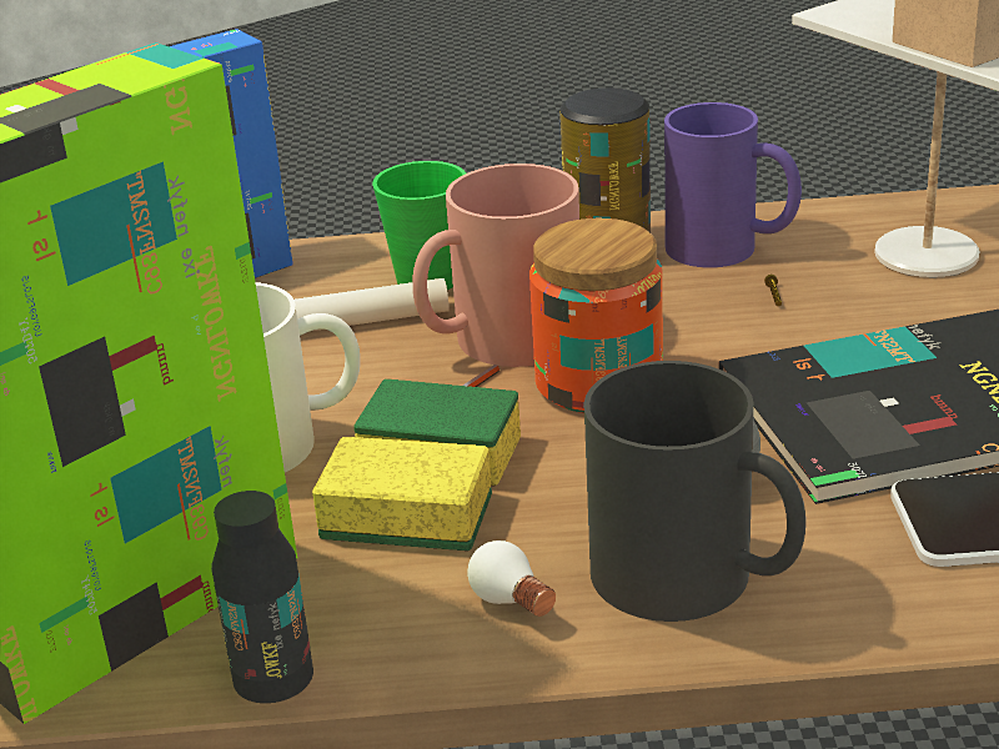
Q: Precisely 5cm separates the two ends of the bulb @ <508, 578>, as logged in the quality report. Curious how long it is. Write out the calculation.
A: Actual span: about 5.0 cm (given)
No estimate is needed, so the answer is 5.0 cm.
